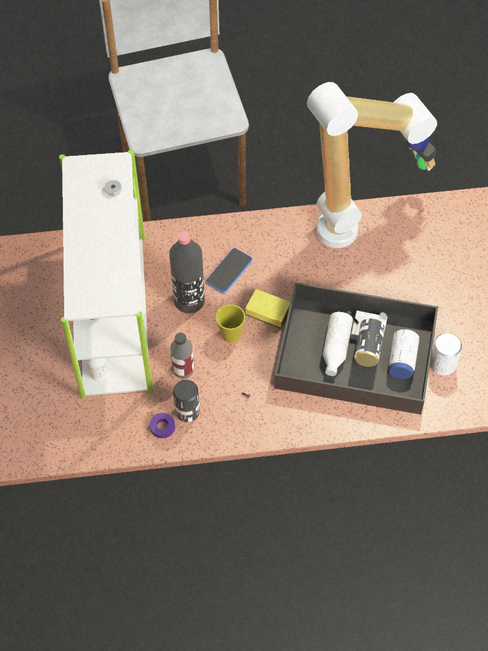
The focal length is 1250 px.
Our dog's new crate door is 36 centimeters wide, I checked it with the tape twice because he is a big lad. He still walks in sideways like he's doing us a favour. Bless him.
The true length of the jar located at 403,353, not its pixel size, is 13 centimeters.
